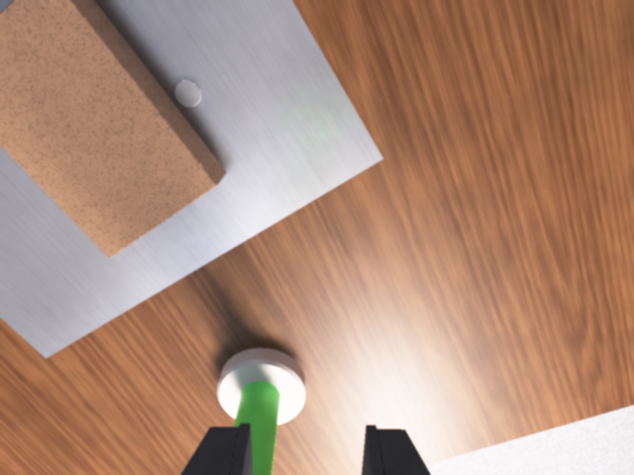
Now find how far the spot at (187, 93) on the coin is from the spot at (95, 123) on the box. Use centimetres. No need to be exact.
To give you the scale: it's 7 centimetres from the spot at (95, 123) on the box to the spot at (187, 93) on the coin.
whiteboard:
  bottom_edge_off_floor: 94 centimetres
From what you told me, 7 centimetres.
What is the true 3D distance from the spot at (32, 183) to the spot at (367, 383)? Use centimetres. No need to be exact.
It comes to 37 centimetres.
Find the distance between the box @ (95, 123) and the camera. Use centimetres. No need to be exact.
31 centimetres from the camera.
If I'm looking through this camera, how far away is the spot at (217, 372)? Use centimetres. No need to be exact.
Depth: 45 centimetres.
